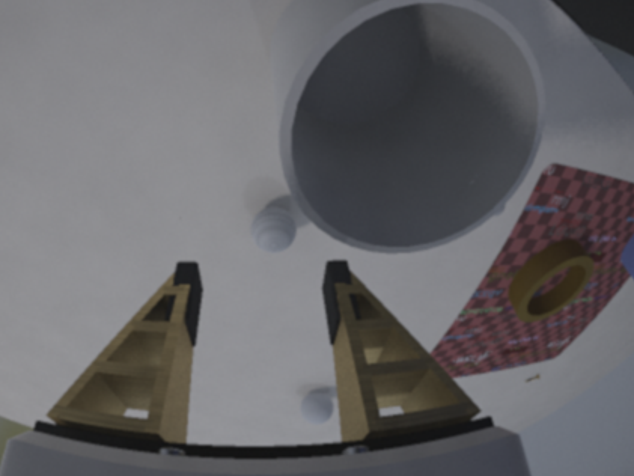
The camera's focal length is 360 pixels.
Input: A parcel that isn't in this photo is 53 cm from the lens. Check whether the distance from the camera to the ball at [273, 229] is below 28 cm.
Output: yes
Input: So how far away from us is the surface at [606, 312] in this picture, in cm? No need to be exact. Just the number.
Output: 44
